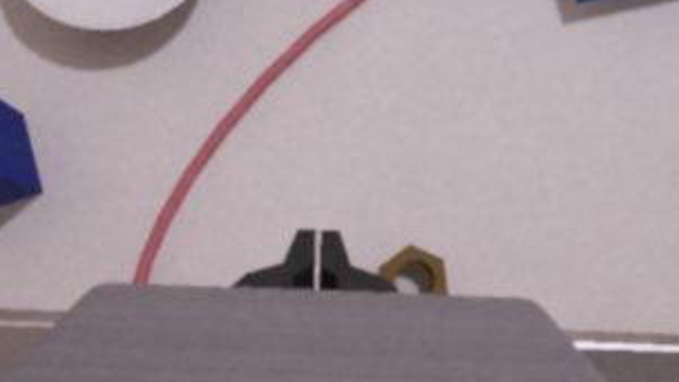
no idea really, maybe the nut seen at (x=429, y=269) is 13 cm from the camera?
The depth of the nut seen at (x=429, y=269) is 26 cm.
